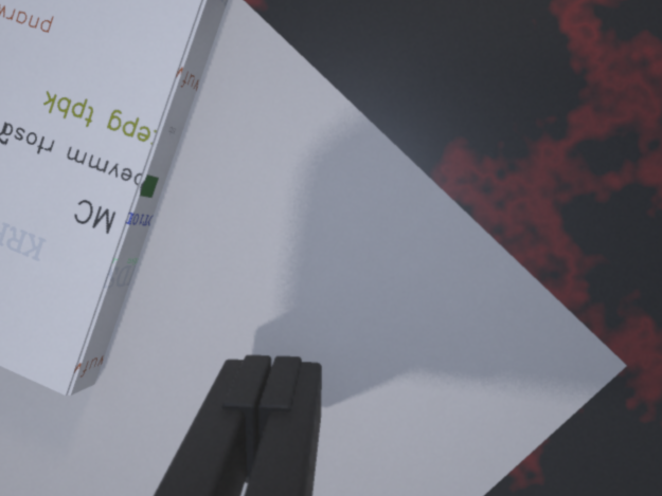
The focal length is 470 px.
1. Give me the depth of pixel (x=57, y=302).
6 inches
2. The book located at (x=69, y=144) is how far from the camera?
6 inches
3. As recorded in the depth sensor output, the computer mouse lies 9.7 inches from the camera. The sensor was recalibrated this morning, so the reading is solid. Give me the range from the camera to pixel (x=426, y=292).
5.8 inches
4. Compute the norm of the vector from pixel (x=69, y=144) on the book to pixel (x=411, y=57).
4.4 inches
